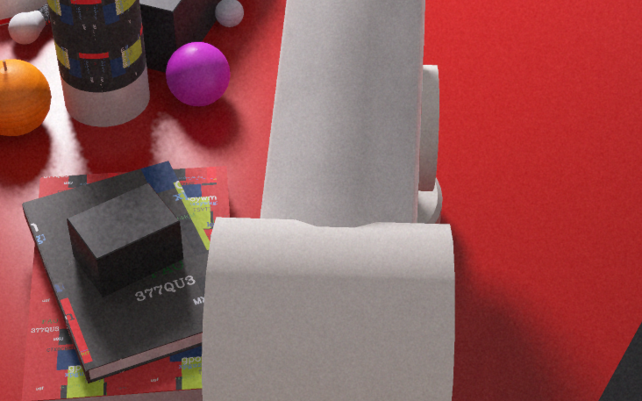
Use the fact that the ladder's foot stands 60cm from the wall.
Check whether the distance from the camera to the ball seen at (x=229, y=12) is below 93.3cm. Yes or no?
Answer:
No.
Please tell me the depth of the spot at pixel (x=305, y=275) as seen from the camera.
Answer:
About 55.6cm.
